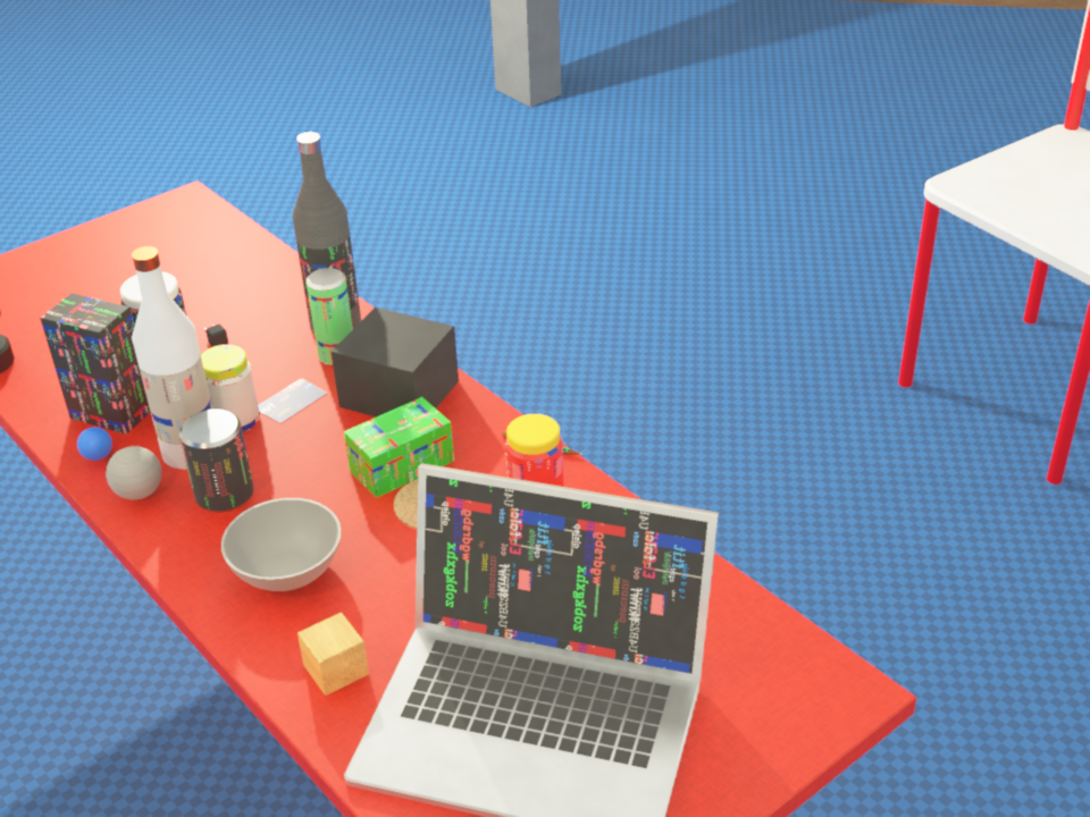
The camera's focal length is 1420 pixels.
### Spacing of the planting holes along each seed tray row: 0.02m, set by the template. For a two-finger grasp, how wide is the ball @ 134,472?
0.06m.

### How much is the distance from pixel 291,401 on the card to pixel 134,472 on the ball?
0.27m.

